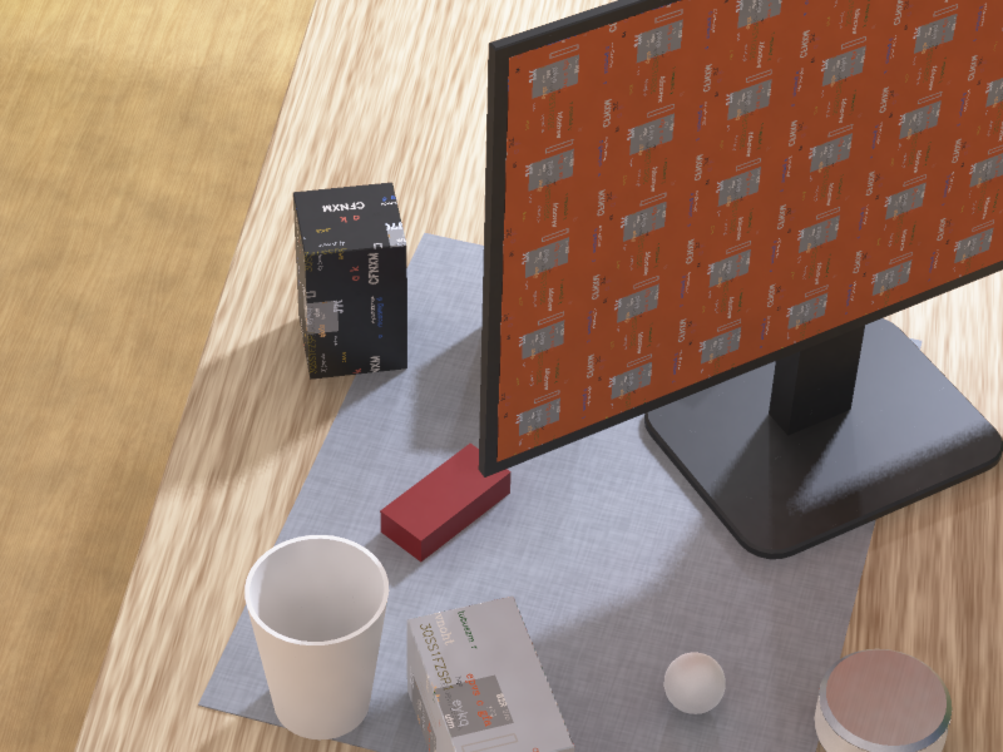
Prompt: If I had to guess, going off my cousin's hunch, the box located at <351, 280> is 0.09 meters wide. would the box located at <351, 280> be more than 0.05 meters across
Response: yes

